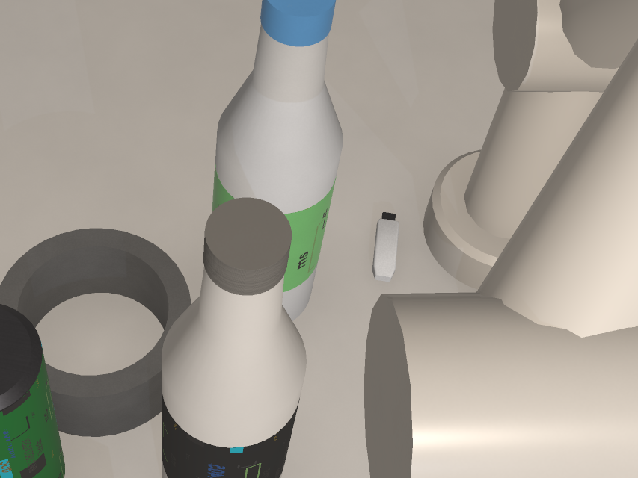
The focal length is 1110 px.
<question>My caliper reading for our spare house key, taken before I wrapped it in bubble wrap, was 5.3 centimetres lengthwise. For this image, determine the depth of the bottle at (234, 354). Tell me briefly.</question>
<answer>Along the camera's viewing axis, the bottle at (234, 354) is 41.9 centimetres out.</answer>
